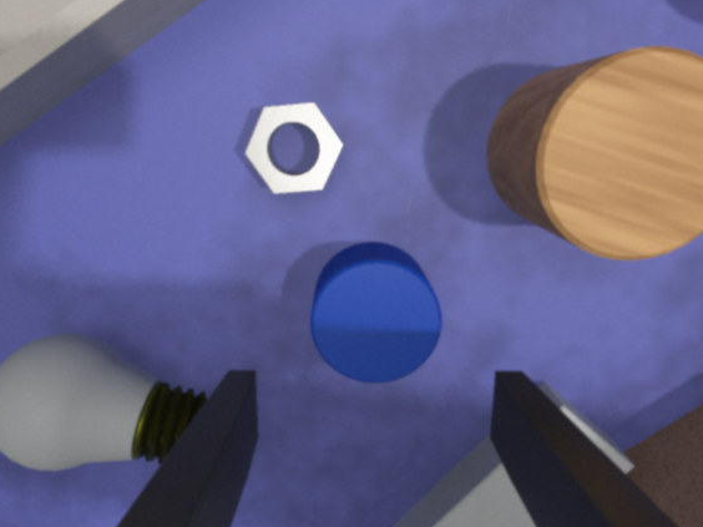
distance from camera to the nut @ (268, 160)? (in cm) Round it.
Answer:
16
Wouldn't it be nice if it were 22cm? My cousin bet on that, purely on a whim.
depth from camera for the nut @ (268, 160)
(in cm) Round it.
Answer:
16
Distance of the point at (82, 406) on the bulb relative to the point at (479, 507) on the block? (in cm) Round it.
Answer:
14
